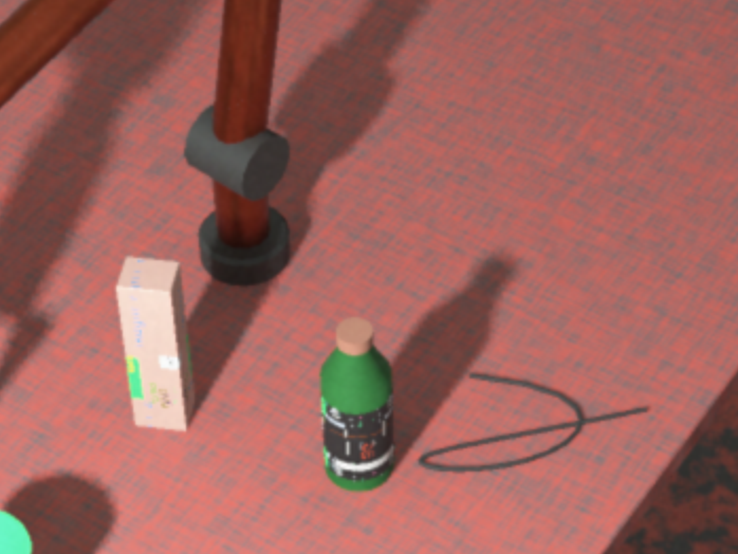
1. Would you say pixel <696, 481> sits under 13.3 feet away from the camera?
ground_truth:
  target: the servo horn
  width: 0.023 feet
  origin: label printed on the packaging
yes
